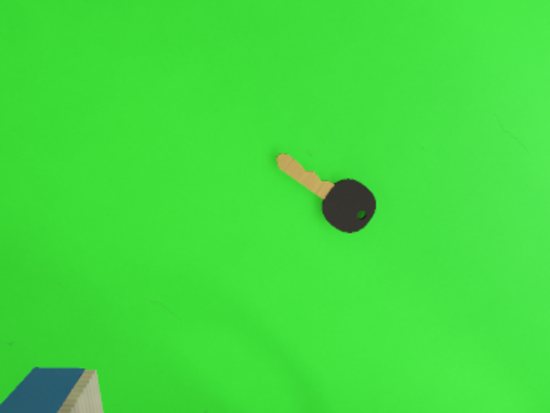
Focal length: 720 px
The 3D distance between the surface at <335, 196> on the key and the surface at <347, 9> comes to 7.9 centimetres.
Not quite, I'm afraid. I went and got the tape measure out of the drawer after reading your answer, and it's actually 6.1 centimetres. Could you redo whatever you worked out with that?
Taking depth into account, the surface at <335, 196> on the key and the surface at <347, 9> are 6.1 centimetres apart.
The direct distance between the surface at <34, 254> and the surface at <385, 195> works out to 11.4 centimetres.
